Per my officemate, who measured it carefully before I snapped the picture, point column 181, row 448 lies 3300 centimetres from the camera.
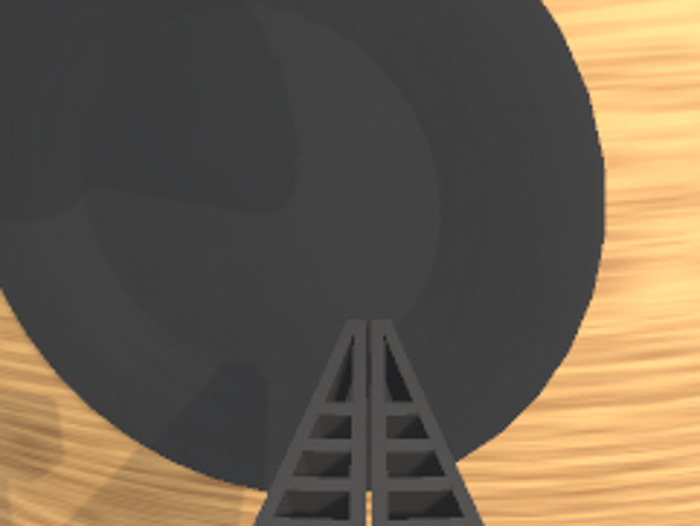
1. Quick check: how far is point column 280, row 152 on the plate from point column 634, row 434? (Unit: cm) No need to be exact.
about 16 centimetres
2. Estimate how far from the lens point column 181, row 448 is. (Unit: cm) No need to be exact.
That 3300 centimetres doesn't fit this picture. I'd estimate 23 centimetres.
